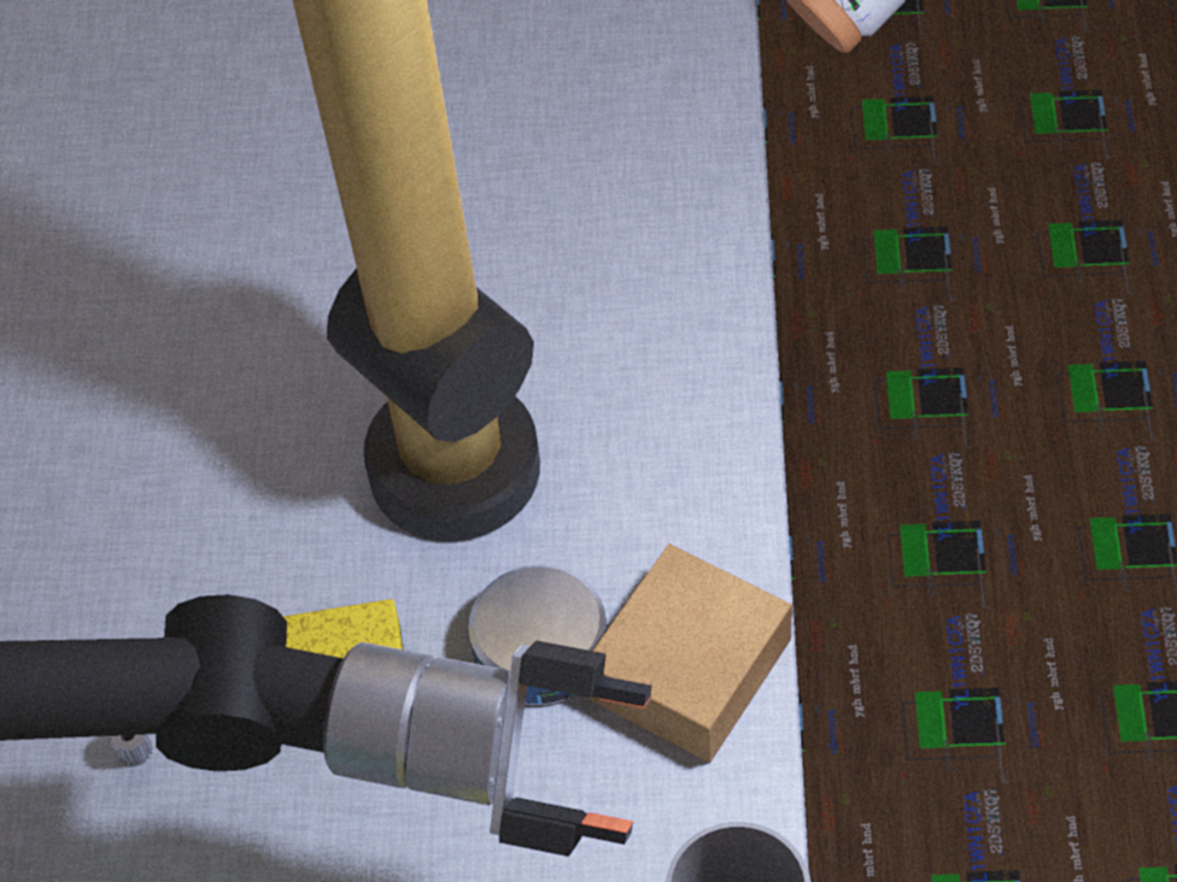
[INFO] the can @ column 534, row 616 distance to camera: 146 cm
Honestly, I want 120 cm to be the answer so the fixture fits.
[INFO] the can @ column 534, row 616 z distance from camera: 146 cm
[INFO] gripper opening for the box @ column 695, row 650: 10 cm
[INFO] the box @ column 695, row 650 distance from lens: 143 cm
